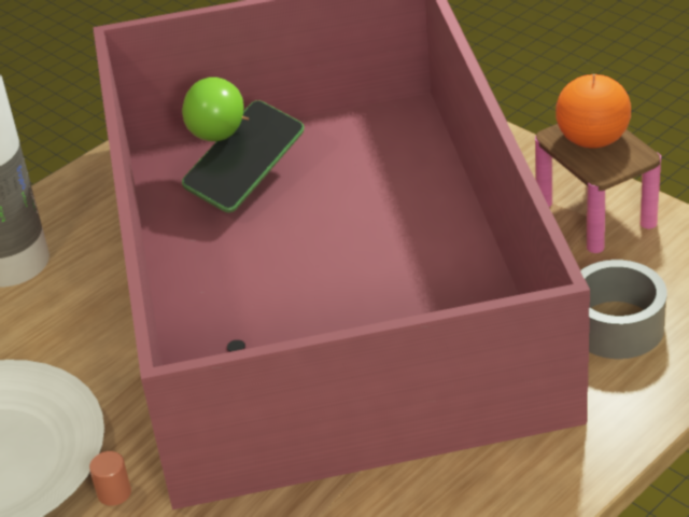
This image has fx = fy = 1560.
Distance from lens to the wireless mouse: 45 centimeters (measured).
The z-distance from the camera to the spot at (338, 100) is 191 centimeters.
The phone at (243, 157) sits 177 centimeters from the camera.
